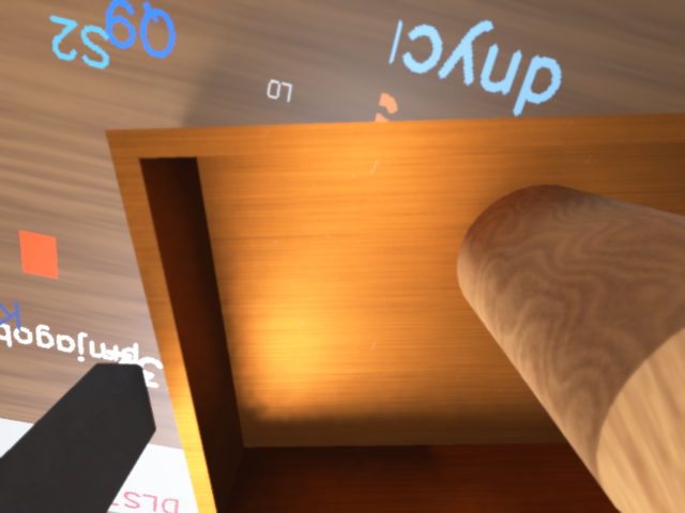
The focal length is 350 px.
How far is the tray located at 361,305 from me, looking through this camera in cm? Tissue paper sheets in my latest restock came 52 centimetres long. 9.6 centimetres.
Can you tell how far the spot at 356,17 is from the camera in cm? 7.6 centimetres.
